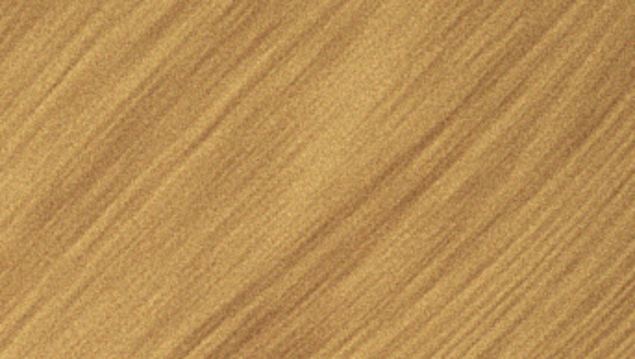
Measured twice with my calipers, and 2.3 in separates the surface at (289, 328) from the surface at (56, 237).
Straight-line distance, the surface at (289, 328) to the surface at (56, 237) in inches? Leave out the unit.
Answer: 2.3
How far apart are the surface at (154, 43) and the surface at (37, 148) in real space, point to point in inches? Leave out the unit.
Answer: 1.3
